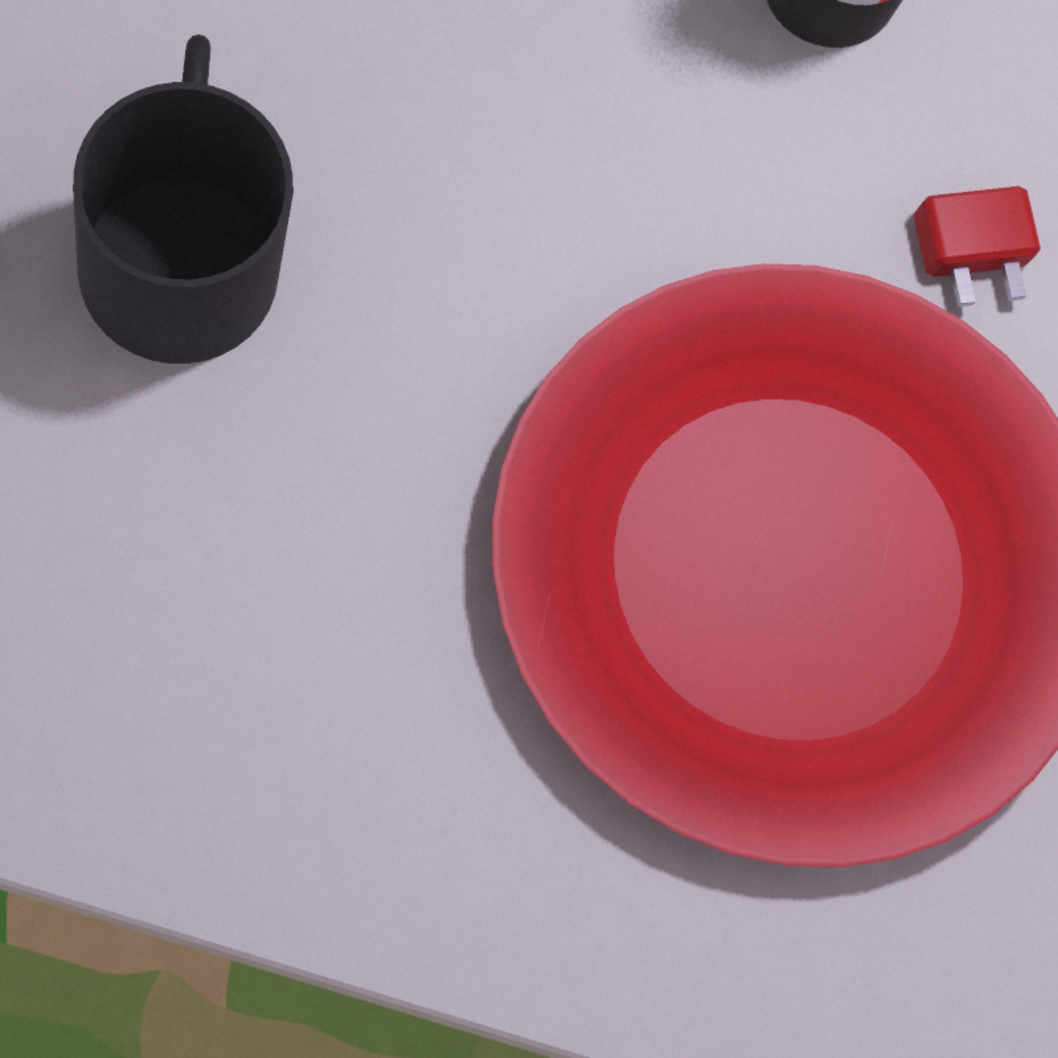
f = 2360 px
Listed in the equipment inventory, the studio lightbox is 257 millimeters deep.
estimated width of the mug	105 millimeters
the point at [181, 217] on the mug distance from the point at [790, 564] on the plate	291 millimeters
